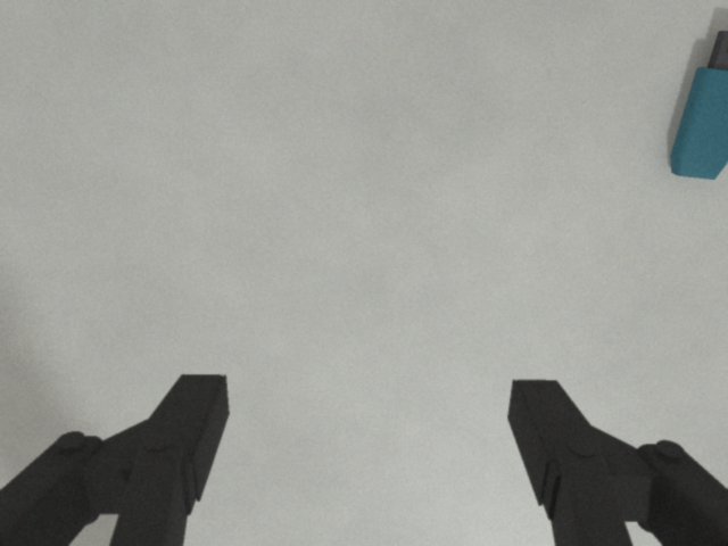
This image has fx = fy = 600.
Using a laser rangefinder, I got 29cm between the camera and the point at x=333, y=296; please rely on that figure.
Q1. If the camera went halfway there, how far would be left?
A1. That comes to 14.5cm.

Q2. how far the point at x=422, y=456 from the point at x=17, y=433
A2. I get 21.9cm.

